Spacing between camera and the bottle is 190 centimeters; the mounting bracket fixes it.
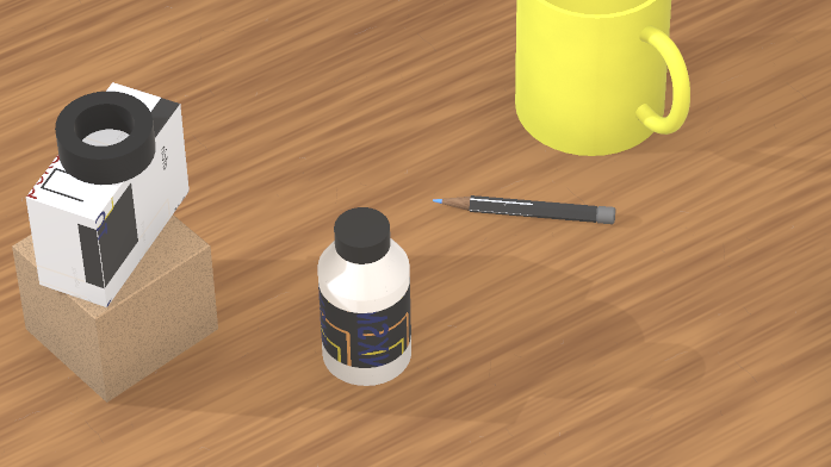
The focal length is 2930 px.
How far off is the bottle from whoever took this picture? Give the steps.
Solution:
Depth = 190.0 cm, as given
There's nothing to calculate: the depth is 190.0 cm.
